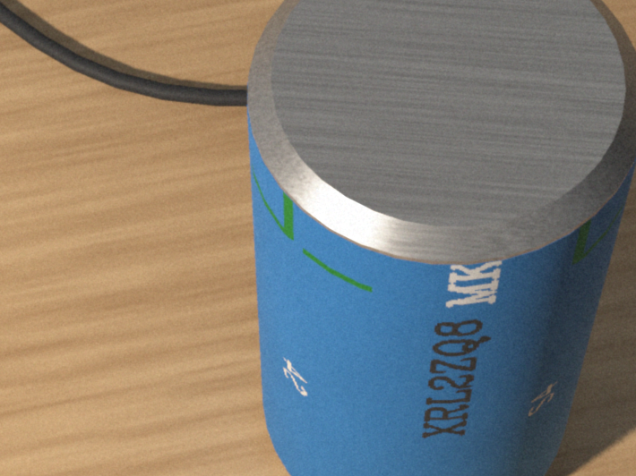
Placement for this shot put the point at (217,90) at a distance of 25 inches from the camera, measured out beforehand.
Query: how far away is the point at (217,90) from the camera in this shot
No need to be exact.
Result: 25 inches.
